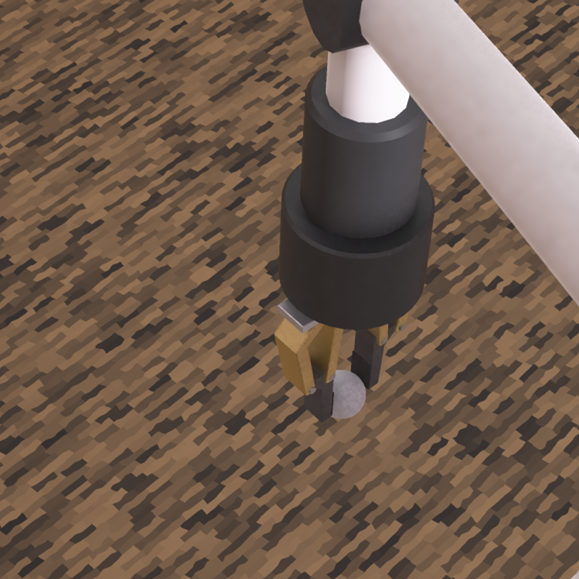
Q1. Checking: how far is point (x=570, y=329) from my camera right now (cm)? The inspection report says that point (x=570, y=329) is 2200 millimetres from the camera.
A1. 220cm

